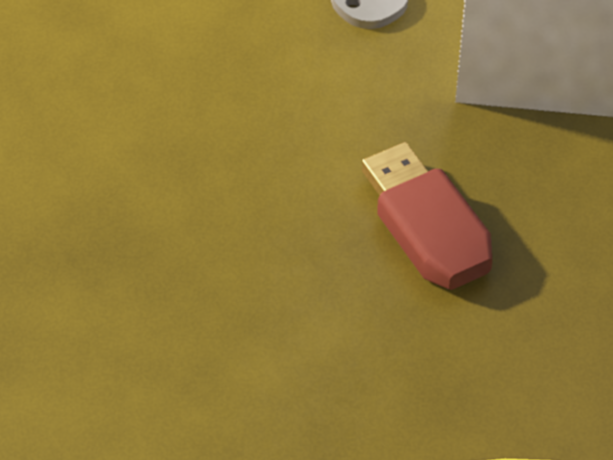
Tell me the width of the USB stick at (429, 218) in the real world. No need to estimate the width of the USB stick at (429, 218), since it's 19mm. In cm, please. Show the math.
True span ≈ 1.9 cm (from the question)
Answer: 1.9 cm
